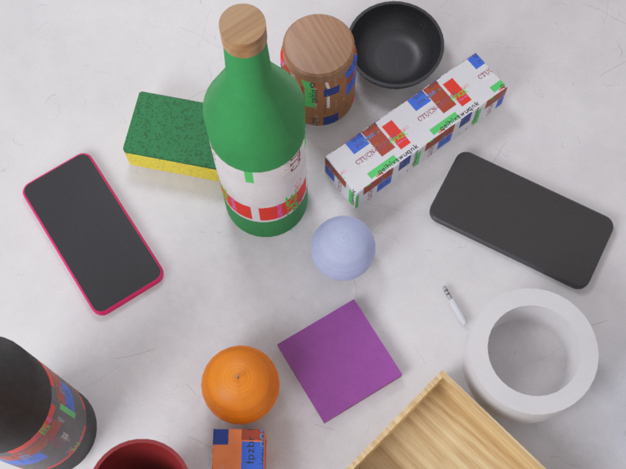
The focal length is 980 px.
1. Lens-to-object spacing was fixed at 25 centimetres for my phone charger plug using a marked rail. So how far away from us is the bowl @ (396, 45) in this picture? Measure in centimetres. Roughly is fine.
95
